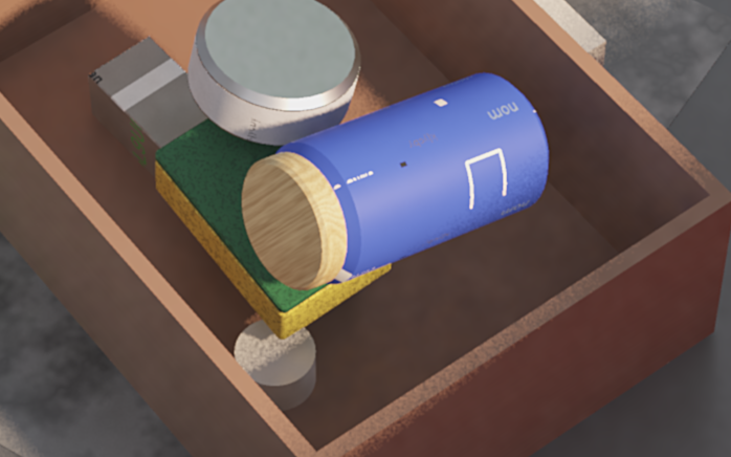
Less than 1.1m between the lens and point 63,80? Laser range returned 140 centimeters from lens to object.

no

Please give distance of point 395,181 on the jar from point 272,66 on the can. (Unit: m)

0.08m

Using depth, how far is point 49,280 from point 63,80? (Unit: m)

0.11m

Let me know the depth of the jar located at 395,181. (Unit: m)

1.23m

